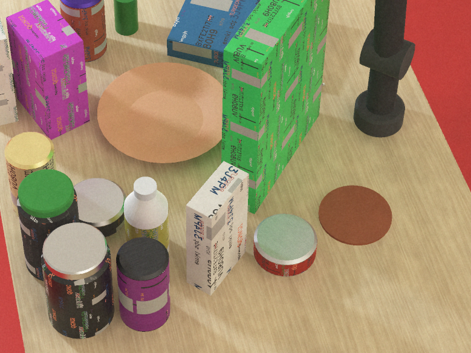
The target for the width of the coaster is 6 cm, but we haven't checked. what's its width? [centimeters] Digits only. 10
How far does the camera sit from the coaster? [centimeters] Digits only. 194
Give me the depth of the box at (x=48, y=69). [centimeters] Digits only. 193
